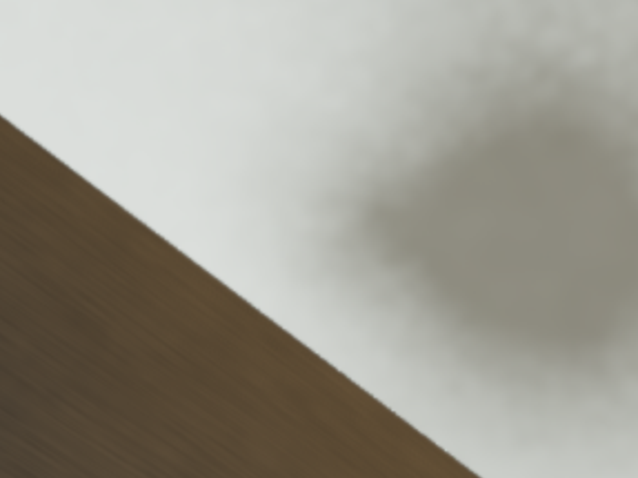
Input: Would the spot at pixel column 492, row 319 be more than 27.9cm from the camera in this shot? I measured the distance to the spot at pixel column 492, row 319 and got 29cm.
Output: Yes
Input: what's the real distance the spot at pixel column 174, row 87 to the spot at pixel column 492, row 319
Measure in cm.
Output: 13.5cm
